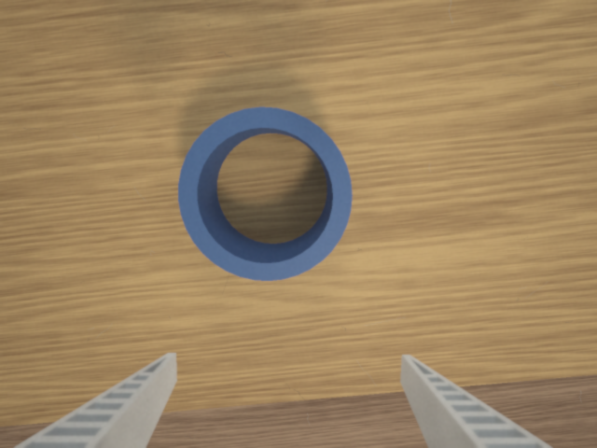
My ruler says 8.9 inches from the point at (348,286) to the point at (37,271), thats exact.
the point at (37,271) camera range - 10.3 inches
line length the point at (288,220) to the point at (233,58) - 4.4 inches
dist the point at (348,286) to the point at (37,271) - 8.9 inches
